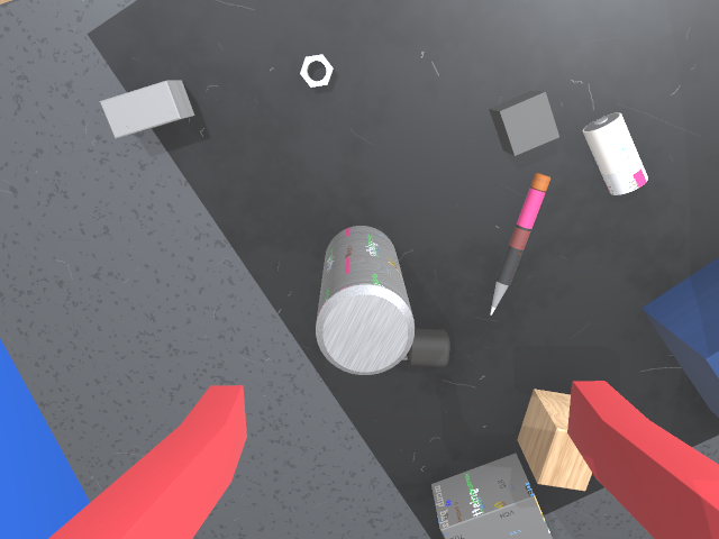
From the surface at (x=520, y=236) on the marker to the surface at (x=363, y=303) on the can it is 16.9 centimetres.
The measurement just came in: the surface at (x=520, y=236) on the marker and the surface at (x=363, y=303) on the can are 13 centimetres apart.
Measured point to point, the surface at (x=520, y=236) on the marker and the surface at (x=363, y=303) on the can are 13 centimetres apart.
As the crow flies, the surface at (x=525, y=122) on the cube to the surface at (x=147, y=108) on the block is 18.4 centimetres.
